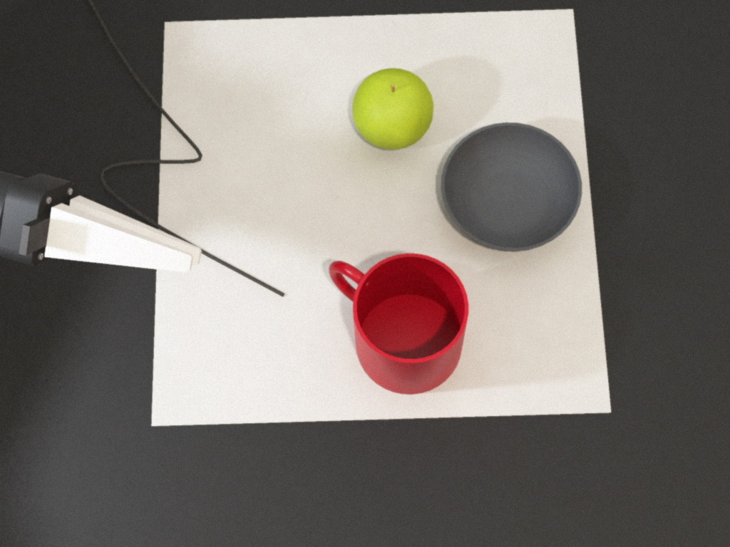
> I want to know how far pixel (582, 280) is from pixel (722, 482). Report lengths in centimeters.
20.3 centimetres
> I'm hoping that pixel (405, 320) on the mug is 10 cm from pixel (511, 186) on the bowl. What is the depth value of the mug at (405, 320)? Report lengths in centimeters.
109 centimetres
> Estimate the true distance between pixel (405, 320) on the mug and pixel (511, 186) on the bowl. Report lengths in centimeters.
15.5 centimetres
